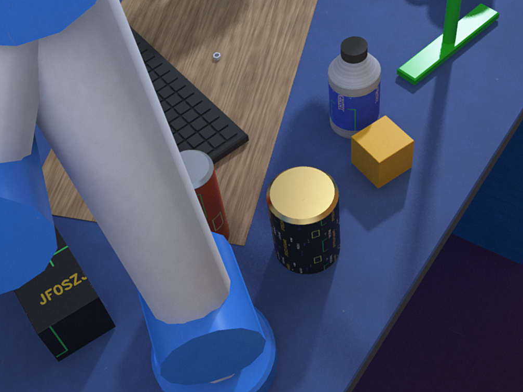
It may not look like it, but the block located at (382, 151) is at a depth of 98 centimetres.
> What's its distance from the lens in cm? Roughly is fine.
98 centimetres.
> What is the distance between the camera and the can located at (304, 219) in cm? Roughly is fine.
87 centimetres.
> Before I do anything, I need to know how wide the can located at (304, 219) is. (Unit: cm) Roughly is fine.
8 centimetres.
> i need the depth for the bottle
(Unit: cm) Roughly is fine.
99 centimetres.
